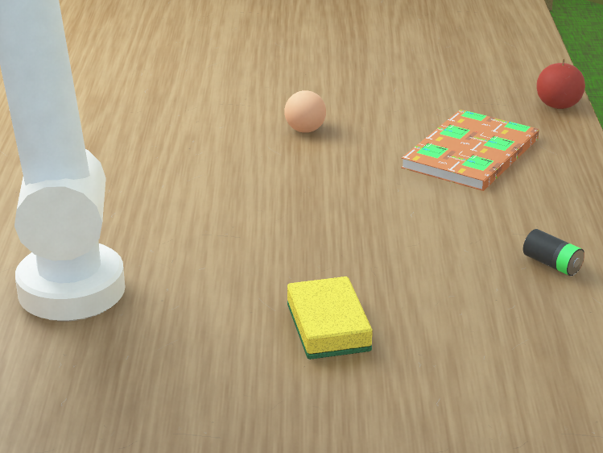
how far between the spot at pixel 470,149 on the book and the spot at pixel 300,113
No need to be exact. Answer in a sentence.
The vector from the spot at pixel 470,149 on the book to the spot at pixel 300,113 has a length of 0.2 m.
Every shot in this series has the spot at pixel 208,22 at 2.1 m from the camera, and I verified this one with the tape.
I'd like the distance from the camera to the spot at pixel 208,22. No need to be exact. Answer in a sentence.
The z-distance from the camera to the spot at pixel 208,22 is 2.1 m.
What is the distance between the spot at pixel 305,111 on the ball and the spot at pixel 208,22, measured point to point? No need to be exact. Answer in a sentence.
Measured in 3D, the distance from the spot at pixel 305,111 on the ball to the spot at pixel 208,22 is 0.5 m.
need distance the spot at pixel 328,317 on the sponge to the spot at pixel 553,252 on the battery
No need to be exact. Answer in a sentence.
The distance from the spot at pixel 328,317 on the sponge to the spot at pixel 553,252 on the battery is 0.3 m.
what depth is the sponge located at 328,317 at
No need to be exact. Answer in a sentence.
The sponge located at 328,317 is at a depth of 1.3 m.
